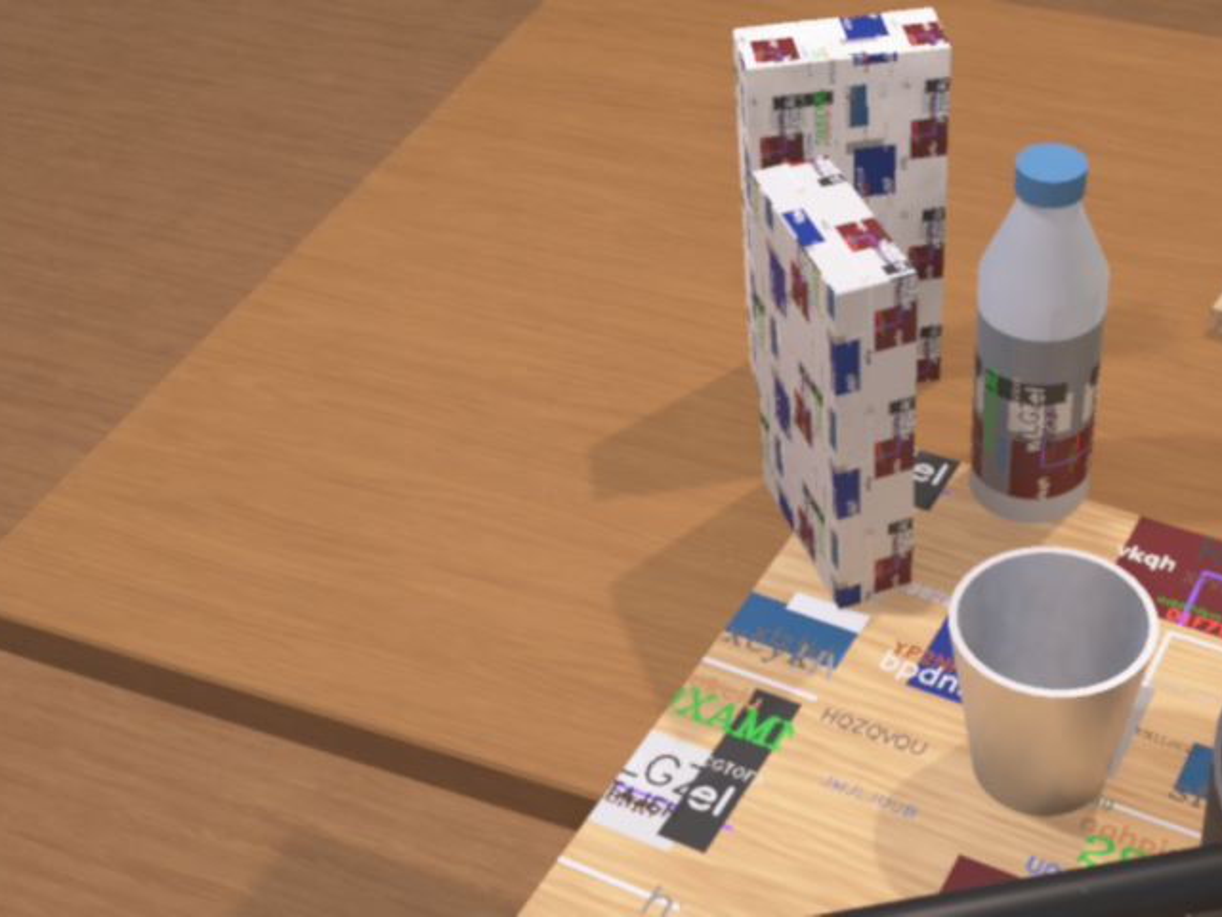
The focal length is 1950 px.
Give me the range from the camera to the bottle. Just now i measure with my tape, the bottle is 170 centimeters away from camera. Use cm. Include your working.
Depth ≈ 170.0 cm (from the question)
There's nothing to calculate: the depth is 170.0 cm.
